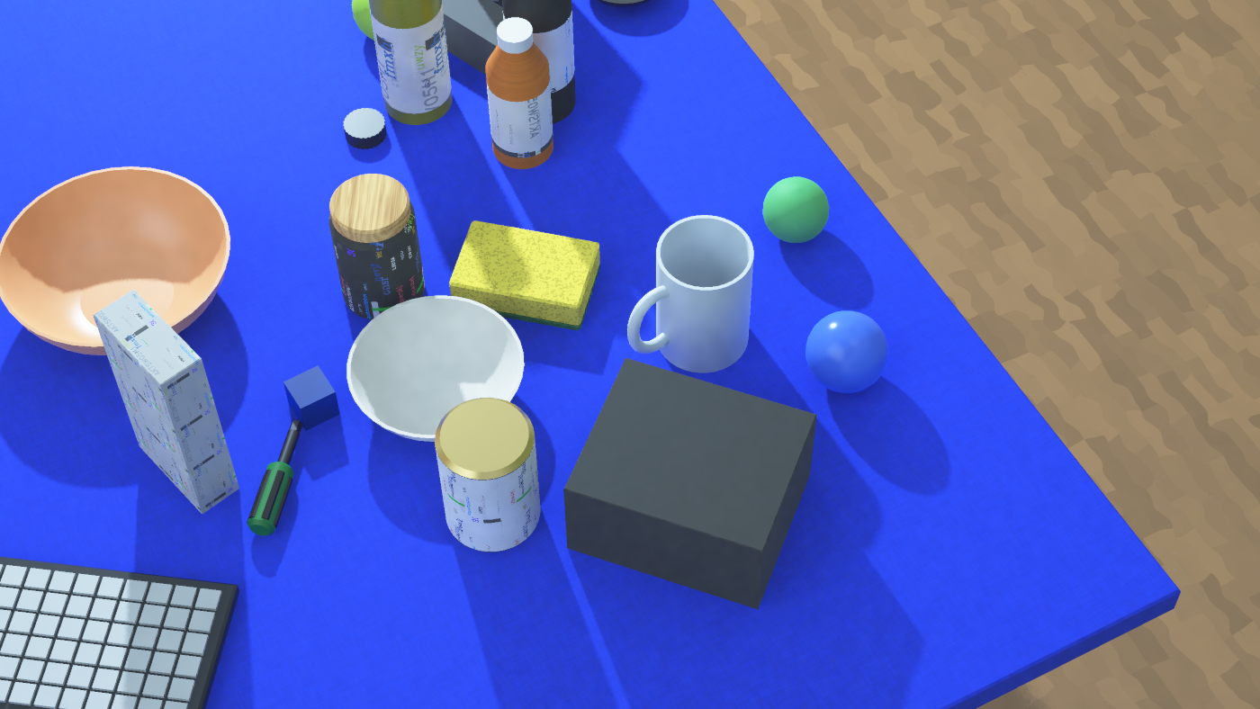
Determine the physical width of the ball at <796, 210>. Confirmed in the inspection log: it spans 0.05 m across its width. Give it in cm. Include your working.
Actual span ≈ 5.0 cm (as stated)
Answer: 5.0 cm
